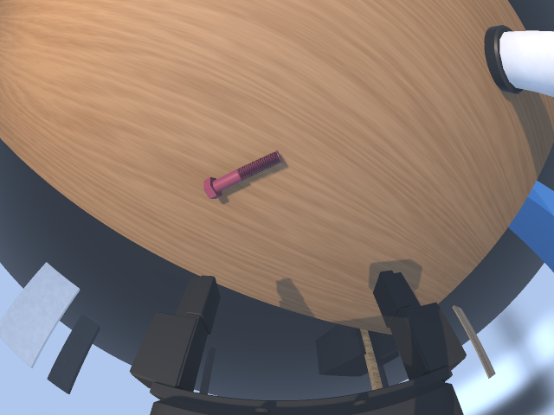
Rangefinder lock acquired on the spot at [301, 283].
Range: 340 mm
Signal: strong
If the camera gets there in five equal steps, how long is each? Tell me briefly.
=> That would be 68 mm.
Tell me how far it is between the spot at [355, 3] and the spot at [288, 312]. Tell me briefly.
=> I get 1952 mm.
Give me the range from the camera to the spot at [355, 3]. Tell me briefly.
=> The camera is 152 mm from the spot at [355, 3].
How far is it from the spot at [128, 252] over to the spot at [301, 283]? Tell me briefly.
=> Straight line: 1691 mm.
